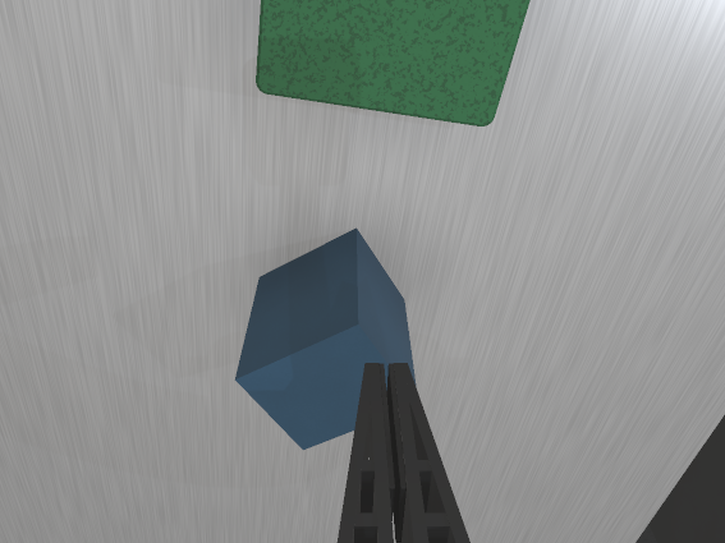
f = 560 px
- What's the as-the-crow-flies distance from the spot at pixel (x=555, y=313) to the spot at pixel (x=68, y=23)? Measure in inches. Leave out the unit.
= 9.2
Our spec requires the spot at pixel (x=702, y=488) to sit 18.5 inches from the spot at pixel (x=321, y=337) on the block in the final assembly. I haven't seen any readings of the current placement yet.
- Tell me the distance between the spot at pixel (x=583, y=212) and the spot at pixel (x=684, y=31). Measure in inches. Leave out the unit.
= 2.9
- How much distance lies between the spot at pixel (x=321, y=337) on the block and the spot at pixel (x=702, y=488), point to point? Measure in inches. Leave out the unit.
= 29.6
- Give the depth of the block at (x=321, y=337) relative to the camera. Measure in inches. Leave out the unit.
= 7.5
